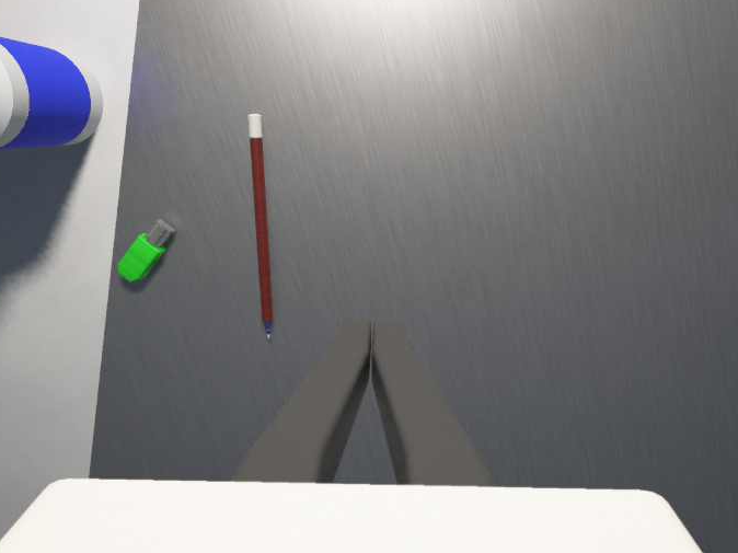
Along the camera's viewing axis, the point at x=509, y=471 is 16 inches out.
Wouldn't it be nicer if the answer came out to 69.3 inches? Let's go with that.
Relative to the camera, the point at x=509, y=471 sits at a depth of 16 inches.
